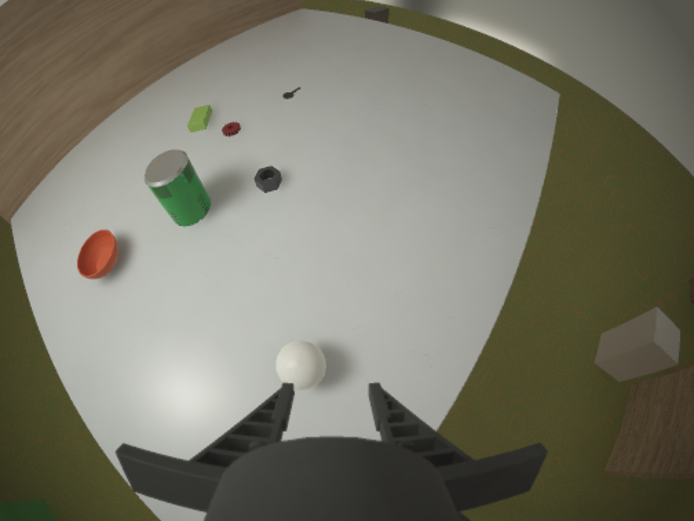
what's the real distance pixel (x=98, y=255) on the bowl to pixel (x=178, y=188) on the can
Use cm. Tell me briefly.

Straight line: 23.1 cm.

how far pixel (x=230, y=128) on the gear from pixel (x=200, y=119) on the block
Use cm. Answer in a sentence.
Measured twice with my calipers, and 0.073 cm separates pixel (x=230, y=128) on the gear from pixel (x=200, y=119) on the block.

That 0.073 cm doesn't fit this picture. I'd estimate 7.9 cm.

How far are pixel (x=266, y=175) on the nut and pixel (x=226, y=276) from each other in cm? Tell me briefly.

Approximately 18.5 cm.

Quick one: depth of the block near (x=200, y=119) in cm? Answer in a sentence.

The block near (x=200, y=119) sits about 54 cm away.

